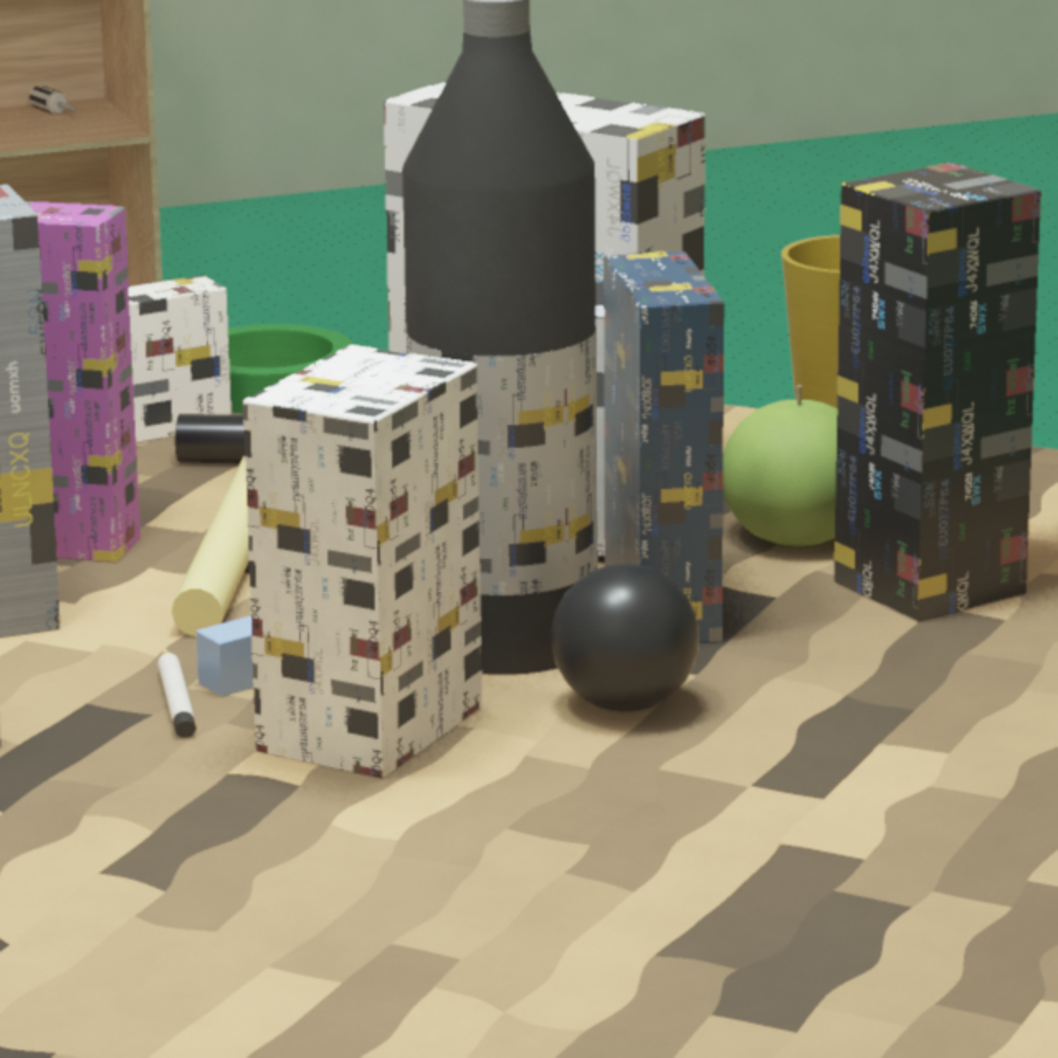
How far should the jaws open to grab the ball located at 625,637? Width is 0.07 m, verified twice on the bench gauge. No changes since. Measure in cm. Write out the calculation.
True size: about 7.0 cm, as given
Answer: 7.0 cm
